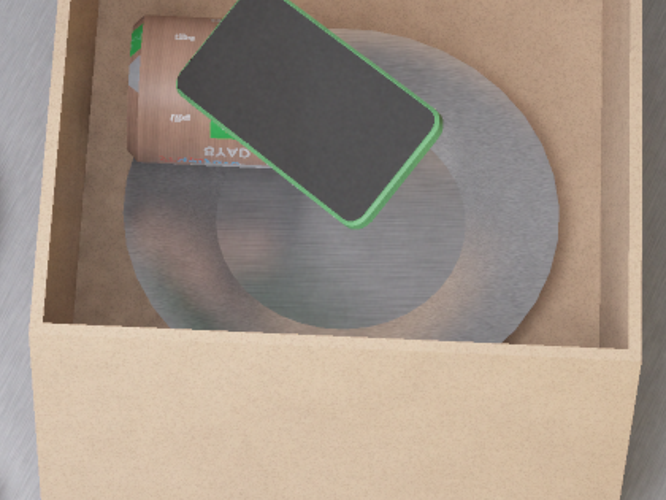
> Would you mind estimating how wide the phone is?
~0.08m
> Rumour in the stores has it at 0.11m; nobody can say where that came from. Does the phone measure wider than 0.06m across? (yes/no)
yes
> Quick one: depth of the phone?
~2.37m
